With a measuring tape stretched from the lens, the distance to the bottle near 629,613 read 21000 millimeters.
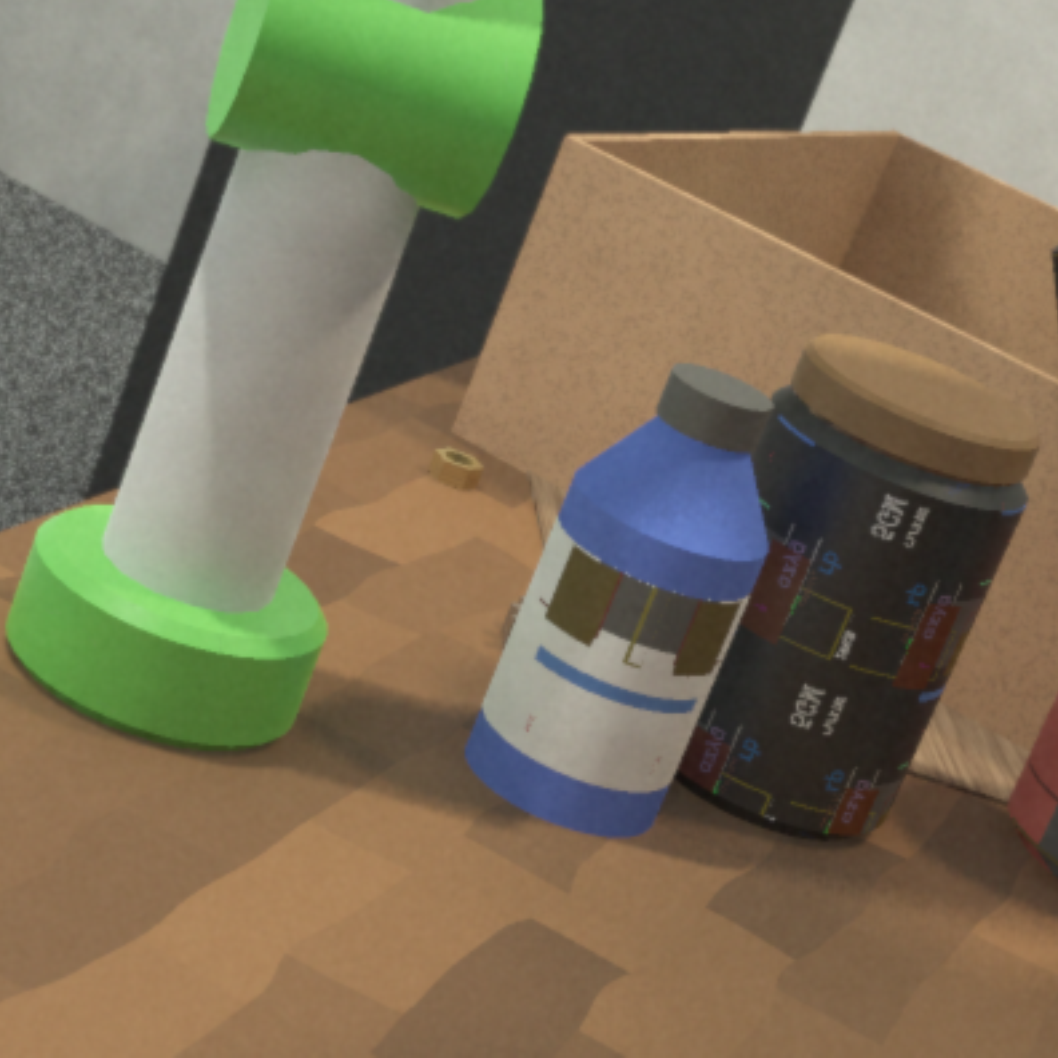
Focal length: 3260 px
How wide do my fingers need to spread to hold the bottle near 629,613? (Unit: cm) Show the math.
21000 millimeters can't be right, so I'll go by the picture.
Depth ≈ 90.7 cm
Opposite edges: (540, 559), (731, 635)
Span in the image = √((731 - 540)² + (635 - 559)²) = 206 px
Real span = depth · span in the image / focal length = 90.7 · 206 / 3260 = 5.7 cm
